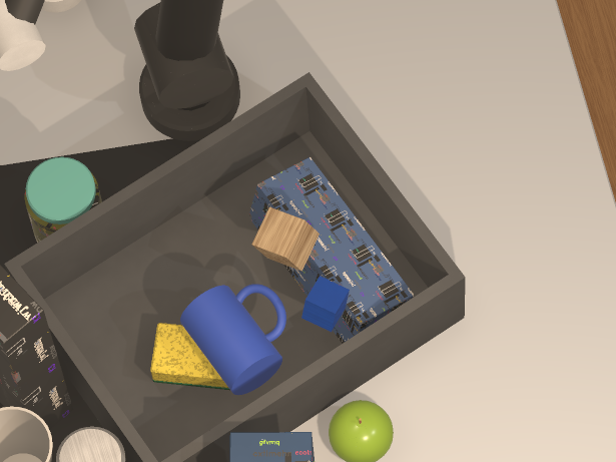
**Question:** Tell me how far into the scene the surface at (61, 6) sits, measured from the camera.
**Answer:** roughly 3.78 m

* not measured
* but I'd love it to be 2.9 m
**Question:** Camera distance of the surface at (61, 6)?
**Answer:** roughly 3.78 m

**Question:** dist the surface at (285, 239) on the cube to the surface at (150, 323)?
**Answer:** roughly 0.21 m

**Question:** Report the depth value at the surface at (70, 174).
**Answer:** roughly 3.59 m

